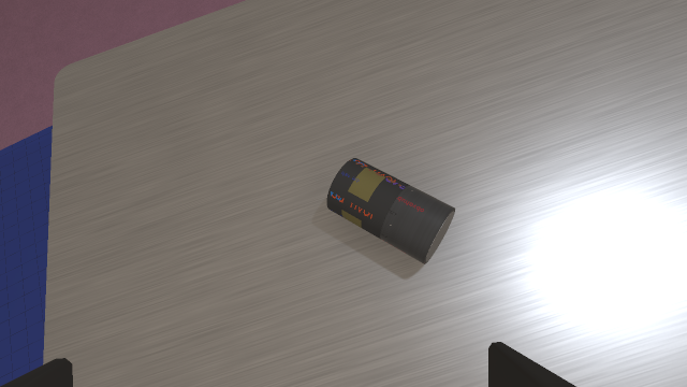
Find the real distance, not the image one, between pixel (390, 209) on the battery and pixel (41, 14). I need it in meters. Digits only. 2.29
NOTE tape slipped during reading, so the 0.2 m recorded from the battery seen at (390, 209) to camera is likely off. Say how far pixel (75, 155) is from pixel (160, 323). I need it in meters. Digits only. 0.15
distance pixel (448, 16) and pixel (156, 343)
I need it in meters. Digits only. 0.28
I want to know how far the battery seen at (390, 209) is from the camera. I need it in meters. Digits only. 0.21
